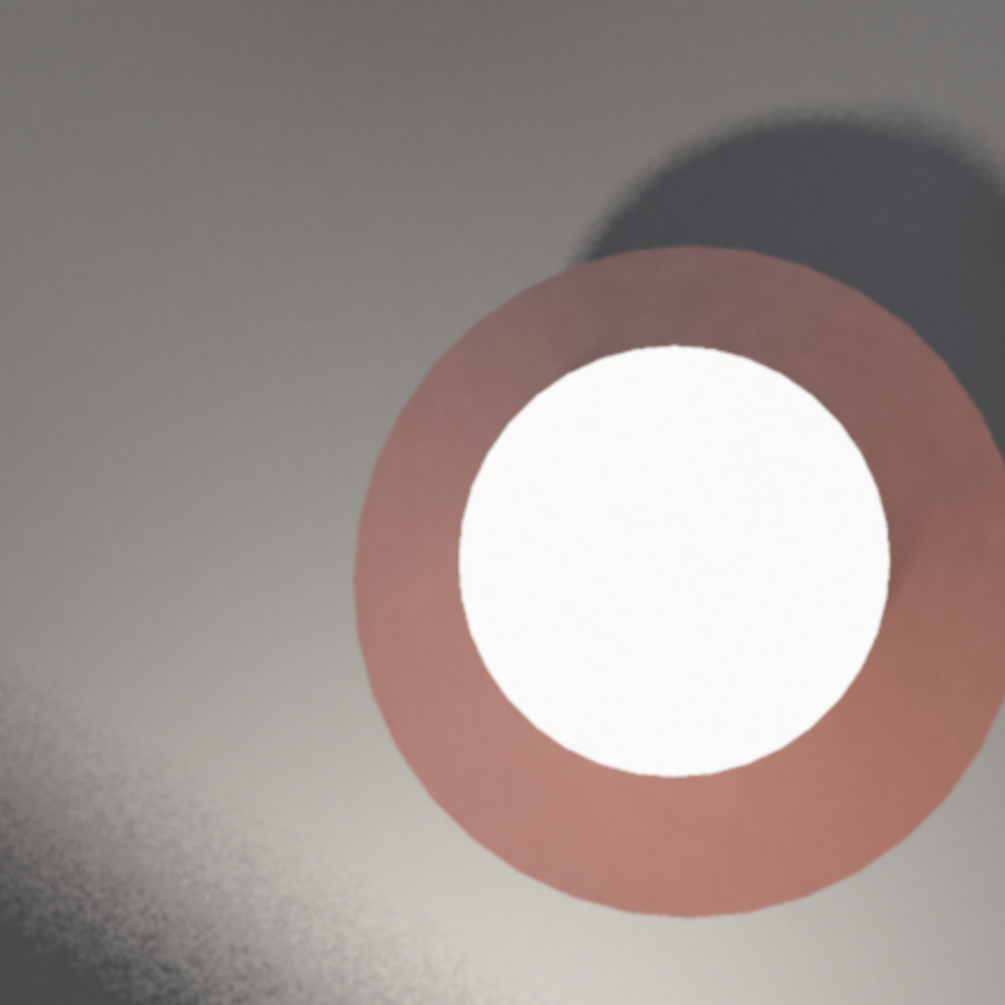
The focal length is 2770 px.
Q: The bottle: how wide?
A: In reality, the bottle is 5.6 cm wide.
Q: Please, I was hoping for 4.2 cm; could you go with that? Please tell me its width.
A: The true width of the bottle is 5.6 cm.
